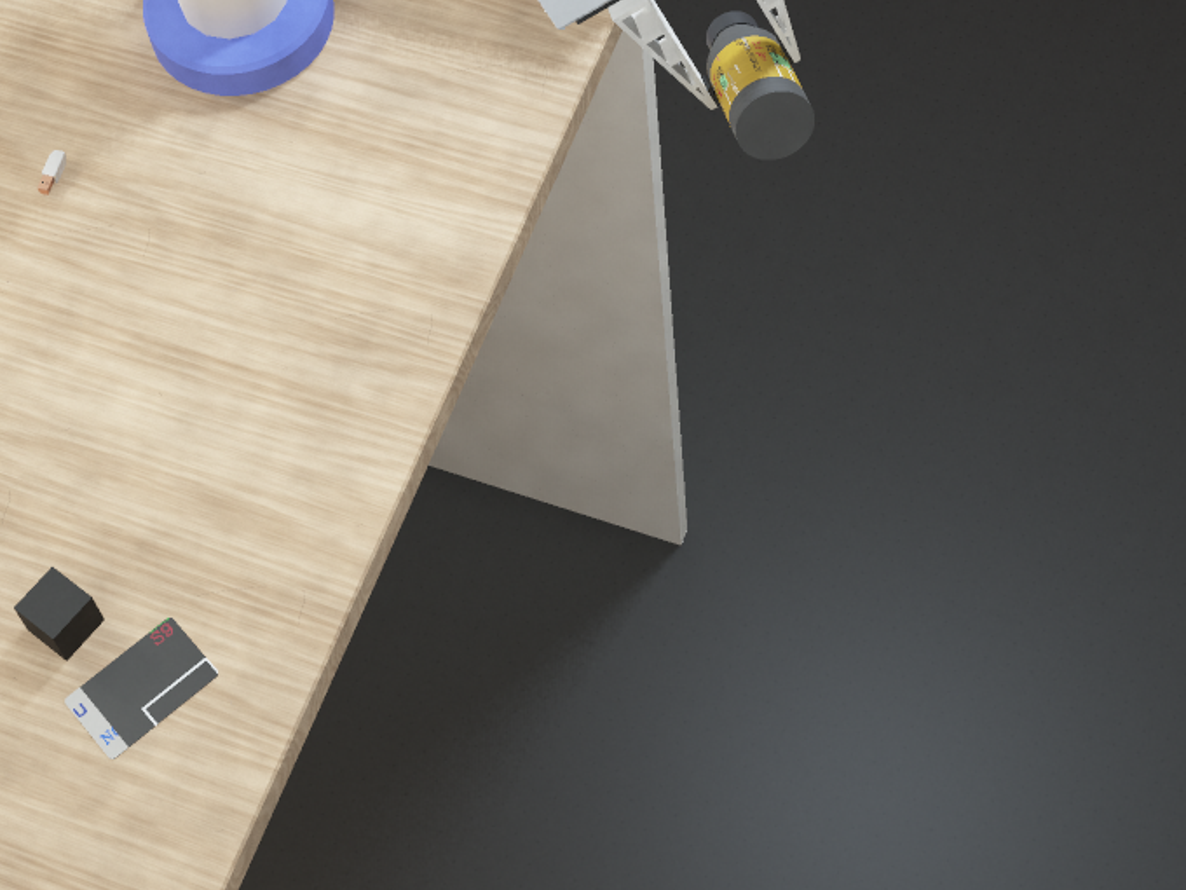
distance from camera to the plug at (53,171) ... 5.9 feet
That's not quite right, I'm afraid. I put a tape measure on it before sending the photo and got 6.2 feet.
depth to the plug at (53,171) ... 6.2 feet
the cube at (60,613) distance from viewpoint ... 5.5 feet
